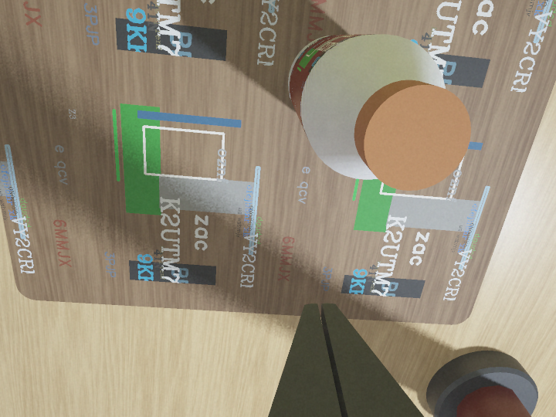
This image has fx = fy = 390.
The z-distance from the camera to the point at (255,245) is 11.4 in.
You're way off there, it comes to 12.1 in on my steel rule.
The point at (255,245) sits 12.1 in from the camera.
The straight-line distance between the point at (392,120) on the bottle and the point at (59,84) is 9.1 in.
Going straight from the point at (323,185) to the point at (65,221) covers 7.6 in.
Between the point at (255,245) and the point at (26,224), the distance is 6.7 in.
